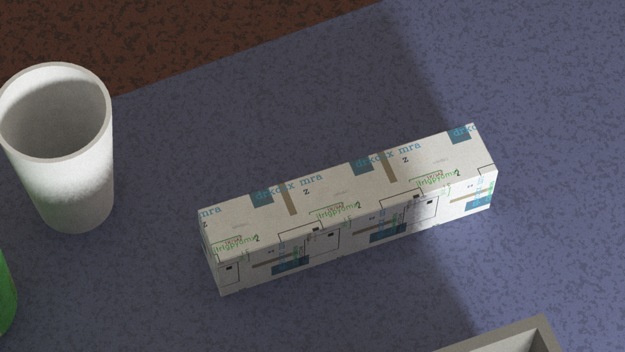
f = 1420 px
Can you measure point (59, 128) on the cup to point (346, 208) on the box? around 18.5 centimeters
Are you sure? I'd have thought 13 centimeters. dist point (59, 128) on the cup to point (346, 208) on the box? around 18.5 centimeters
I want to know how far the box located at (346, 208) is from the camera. around 85.3 centimeters
